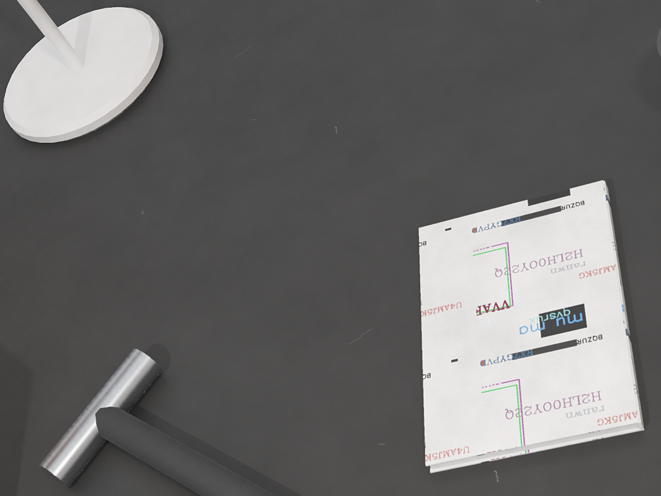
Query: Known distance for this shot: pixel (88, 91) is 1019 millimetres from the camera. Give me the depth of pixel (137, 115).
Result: 1001 millimetres.
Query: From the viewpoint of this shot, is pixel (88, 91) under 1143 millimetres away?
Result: Yes.
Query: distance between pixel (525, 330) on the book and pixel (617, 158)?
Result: 127 millimetres.
